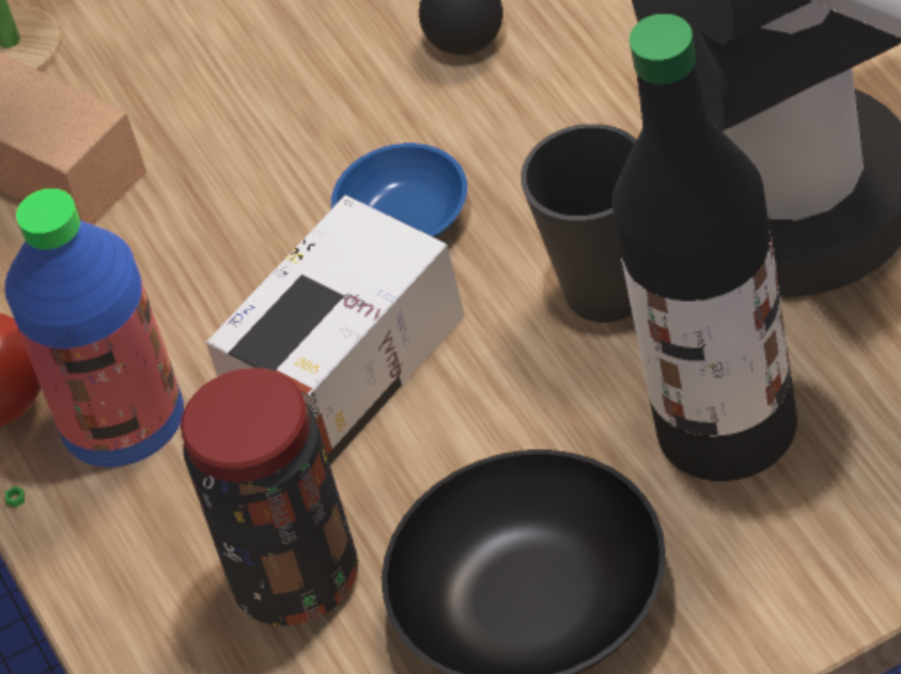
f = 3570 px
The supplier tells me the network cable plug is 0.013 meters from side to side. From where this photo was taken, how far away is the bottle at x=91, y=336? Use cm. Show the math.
Real size: about 6.7 cm
Edge pixels: (27, 349), (149, 303)
Size in the image = sqrt((149 - 27)^2 + (349 - 303)^2) = 130 px
Distance from the camera = focal length * real size / size in the image = 3570 * 6.7 / 130 = 184.0 cm
